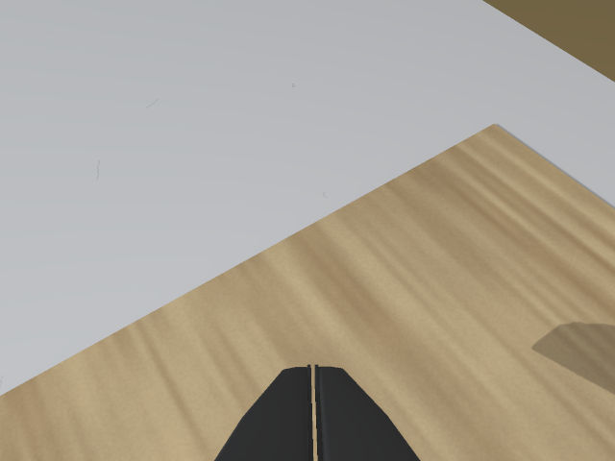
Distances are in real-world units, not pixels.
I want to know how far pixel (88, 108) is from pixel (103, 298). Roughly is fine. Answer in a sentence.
They're about 0.08 metres apart.
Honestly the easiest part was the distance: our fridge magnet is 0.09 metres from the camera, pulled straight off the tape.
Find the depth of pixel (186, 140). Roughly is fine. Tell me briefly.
Roughly 0.19 metres from the viewpoint.
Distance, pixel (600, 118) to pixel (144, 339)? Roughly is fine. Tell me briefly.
Roughly 0.15 metres in a straight line.
